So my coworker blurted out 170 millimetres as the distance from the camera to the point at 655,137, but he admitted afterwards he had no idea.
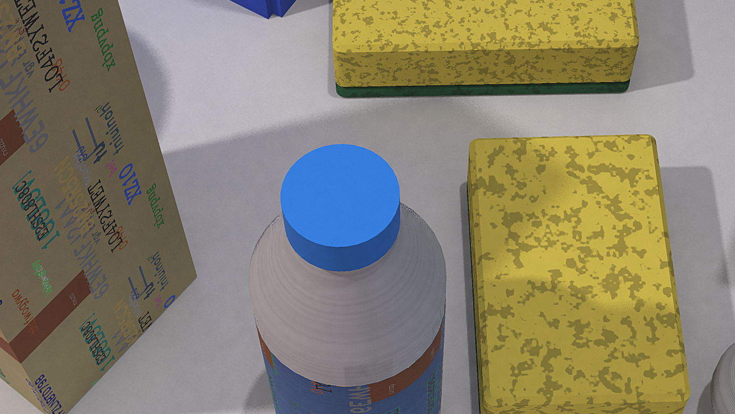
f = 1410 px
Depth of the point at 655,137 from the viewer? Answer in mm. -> 526
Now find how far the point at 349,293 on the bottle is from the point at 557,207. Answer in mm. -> 134
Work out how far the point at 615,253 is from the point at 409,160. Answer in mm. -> 94
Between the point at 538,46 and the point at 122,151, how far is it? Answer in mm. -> 172
